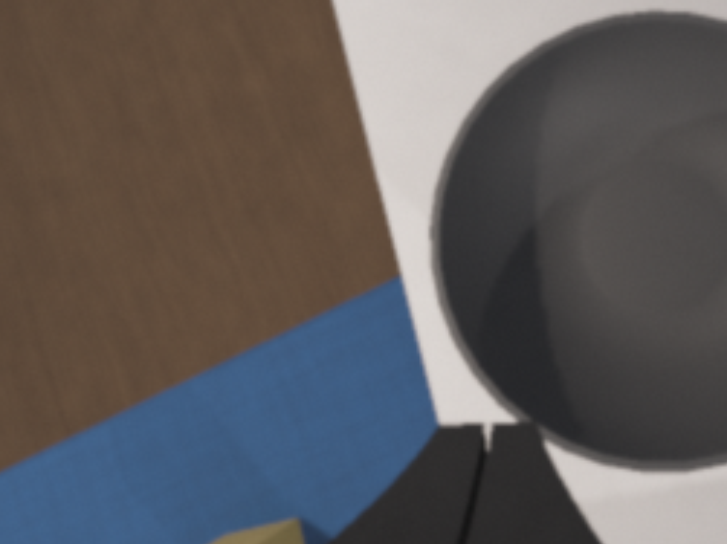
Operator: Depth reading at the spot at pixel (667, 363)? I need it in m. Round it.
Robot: I'd estimate 0.23m.
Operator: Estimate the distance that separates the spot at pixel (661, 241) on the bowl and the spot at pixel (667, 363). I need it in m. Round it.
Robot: roughly 0.04m
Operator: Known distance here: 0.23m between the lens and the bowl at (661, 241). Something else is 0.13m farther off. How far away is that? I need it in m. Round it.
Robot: Going by the figure you gave, it's 0.36m.
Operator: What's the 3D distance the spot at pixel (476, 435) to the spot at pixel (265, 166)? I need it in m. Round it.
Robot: 1.26m
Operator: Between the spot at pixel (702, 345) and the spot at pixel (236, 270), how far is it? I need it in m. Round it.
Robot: Straight line: 1.17m.
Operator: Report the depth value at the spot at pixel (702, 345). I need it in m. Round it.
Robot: The camera is 0.22m from the spot at pixel (702, 345).
